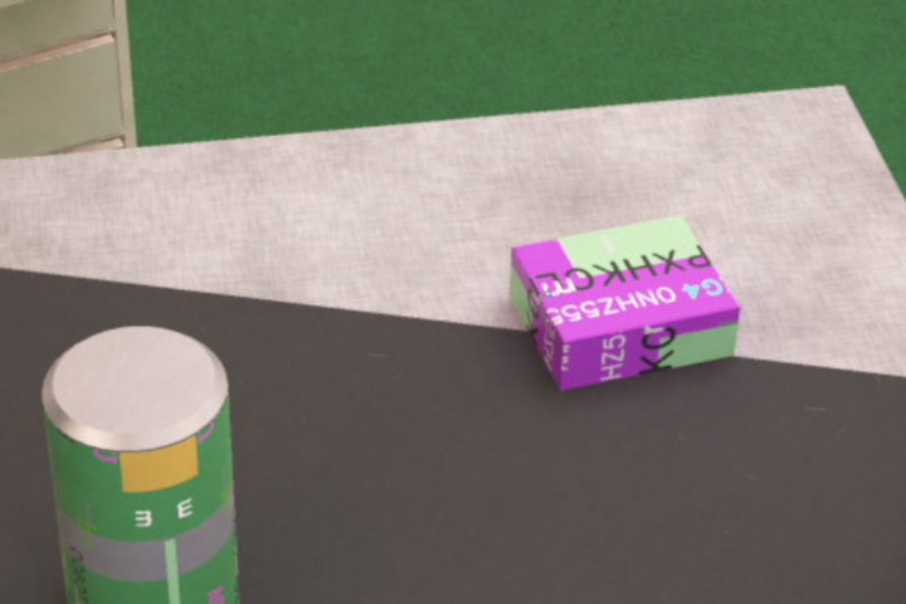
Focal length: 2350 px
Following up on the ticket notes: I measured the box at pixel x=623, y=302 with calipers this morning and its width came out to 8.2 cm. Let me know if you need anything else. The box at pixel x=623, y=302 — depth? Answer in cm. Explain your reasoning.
Physical size = 8.2 cm (as stated)
Endpoints: (523, 321), (721, 281)
Apparent size = √((721 − 523)² + (321 − 281)²) = 202 px
Distance from the camera = focal length × physical size ÷ apparent size = 2350 × 8.2 ÷ 202 = 95.4 cm
